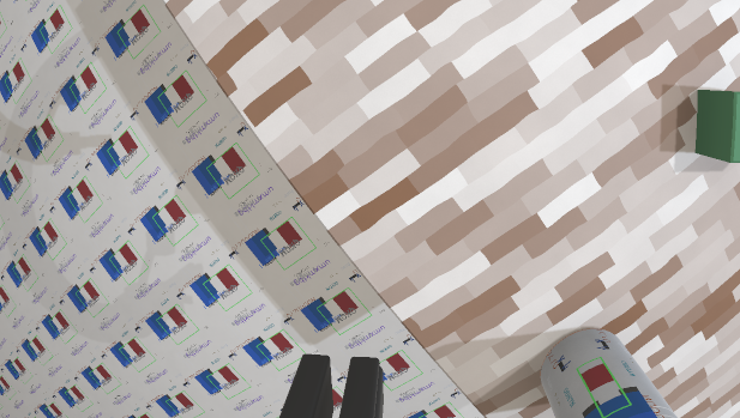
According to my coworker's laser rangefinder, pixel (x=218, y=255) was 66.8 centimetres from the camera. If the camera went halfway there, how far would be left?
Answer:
33.4 centimetres.
